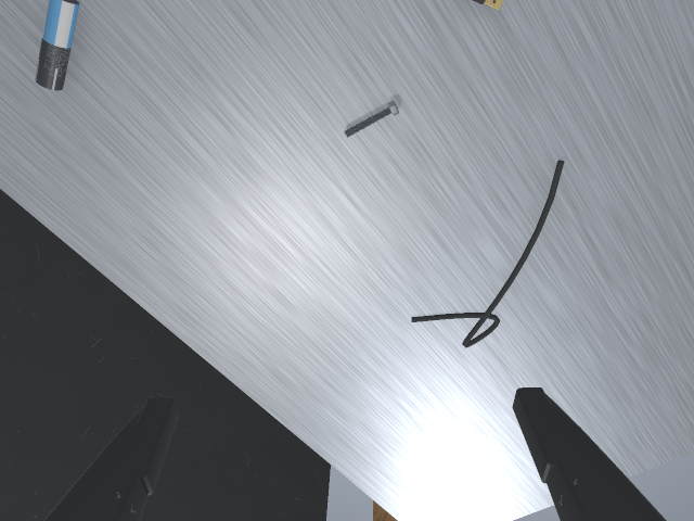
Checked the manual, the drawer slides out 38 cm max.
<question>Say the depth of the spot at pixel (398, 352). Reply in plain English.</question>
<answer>About 49 cm.</answer>
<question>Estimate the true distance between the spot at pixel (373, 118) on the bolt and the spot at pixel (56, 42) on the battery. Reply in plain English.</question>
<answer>approx 23 cm</answer>
